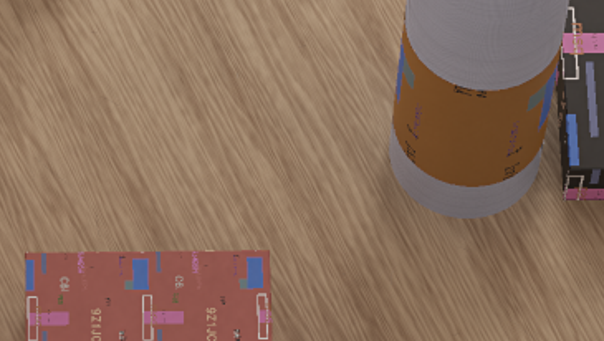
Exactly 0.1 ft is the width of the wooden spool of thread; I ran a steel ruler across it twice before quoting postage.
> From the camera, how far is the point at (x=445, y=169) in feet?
Its depth is about 8.6 ft.
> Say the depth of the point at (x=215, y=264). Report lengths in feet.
8.4 ft, roughly.
